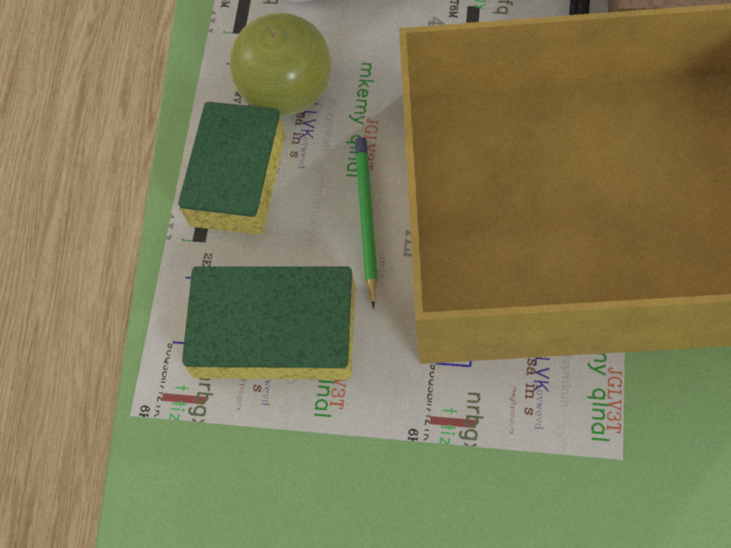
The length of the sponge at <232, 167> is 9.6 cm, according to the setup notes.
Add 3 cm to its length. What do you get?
12.6 cm
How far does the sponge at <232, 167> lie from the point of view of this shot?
79.9 cm
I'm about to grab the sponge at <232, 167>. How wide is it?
6.5 cm
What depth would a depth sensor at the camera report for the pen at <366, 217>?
80.5 cm
